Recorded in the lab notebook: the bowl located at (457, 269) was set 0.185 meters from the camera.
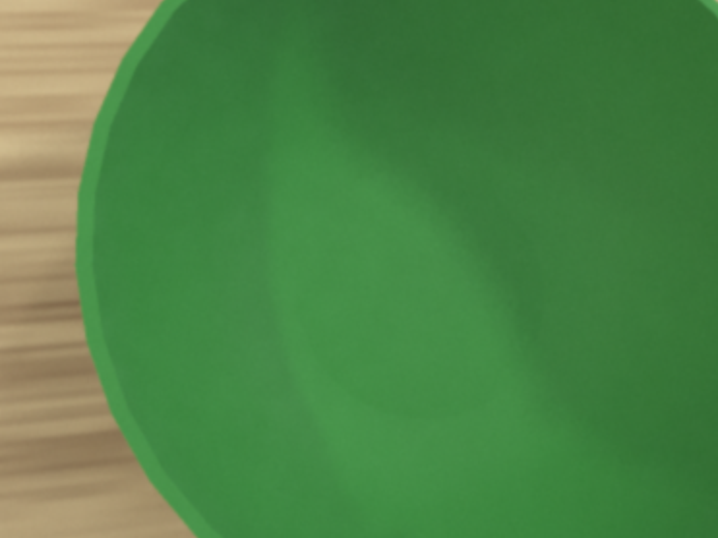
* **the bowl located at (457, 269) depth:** 0.185 meters
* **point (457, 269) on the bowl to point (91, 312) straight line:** 0.073 meters
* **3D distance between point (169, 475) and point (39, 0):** 0.095 meters
